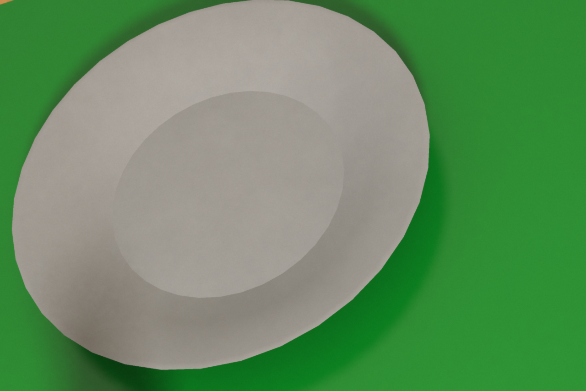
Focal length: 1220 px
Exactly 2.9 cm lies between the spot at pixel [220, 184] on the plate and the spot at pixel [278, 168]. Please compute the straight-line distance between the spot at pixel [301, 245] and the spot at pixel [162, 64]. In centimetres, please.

13.5 cm

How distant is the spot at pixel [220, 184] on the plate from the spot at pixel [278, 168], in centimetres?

2.9 cm

